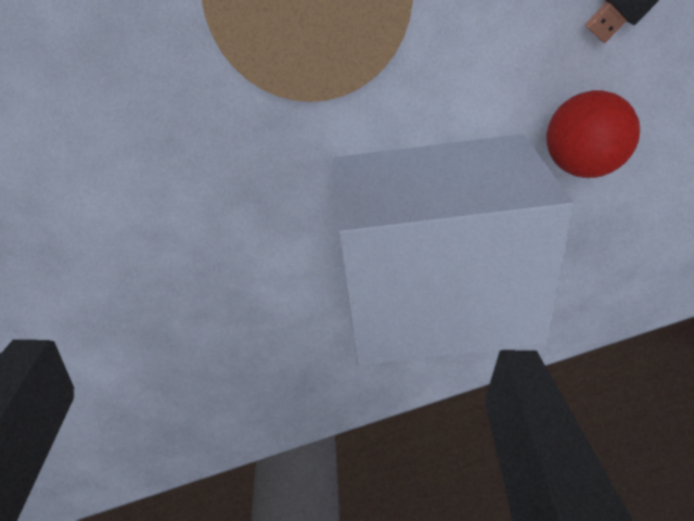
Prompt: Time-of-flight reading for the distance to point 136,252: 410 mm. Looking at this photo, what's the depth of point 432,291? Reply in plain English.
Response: The depth at point 432,291 is 332 mm.

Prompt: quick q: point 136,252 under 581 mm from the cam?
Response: Yes.

